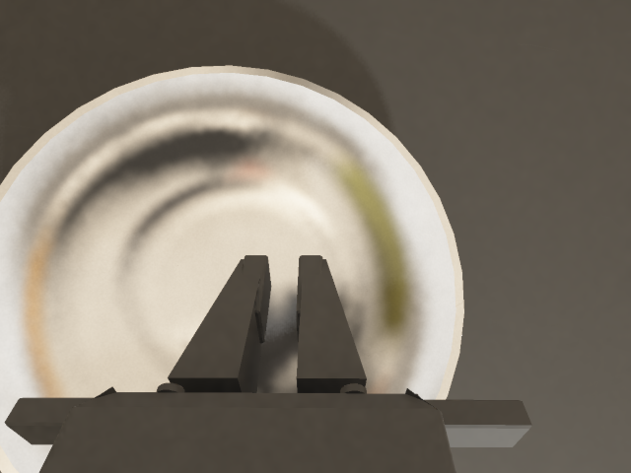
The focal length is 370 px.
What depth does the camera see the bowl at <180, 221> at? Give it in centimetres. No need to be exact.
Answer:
16 centimeters
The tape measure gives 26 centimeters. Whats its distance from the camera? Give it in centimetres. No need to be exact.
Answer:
26 centimeters
